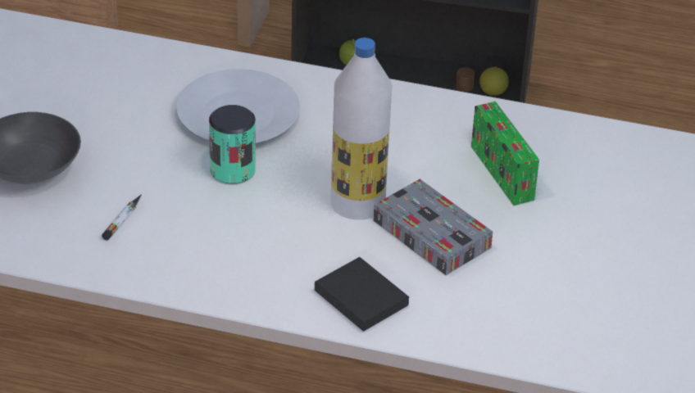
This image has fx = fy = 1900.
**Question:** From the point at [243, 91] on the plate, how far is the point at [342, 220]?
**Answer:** ~0.37 m

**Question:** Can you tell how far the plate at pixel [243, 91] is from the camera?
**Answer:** ~3.23 m

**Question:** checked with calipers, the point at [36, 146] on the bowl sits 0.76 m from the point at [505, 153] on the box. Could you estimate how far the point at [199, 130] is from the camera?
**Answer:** ~3.12 m

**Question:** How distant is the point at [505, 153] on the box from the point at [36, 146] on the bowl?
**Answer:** 0.76 m

